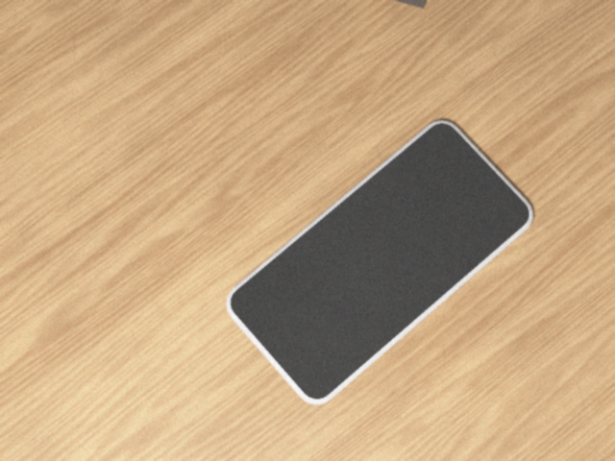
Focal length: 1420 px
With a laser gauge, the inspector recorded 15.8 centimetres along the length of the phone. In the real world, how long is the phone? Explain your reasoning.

True size ≈ 15.8 cm (from the question)
Answer: 15.8 cm
